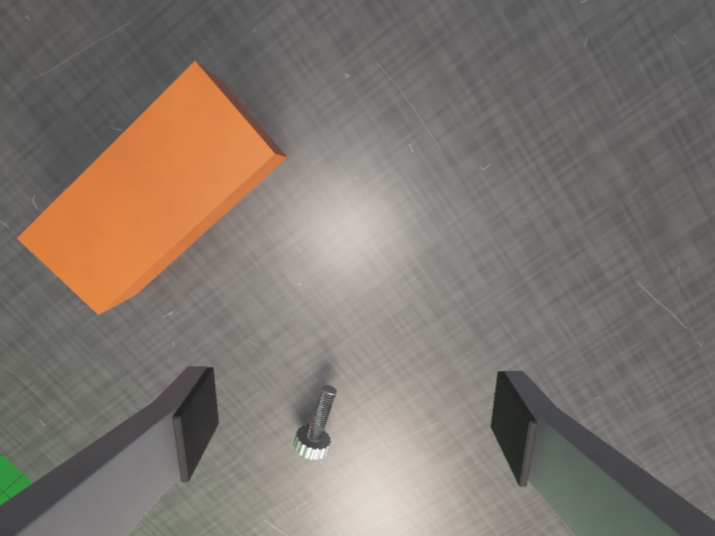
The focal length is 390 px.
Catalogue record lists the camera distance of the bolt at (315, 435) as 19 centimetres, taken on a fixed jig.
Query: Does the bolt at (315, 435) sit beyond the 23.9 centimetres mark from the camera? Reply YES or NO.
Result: NO
